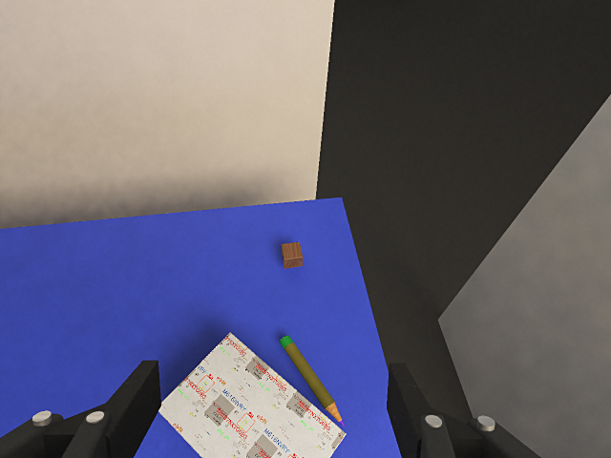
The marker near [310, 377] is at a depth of 45 cm.
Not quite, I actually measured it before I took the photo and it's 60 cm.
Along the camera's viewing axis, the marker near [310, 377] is 60 cm out.
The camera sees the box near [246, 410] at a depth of 52 cm.
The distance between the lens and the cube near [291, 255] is 70 cm.
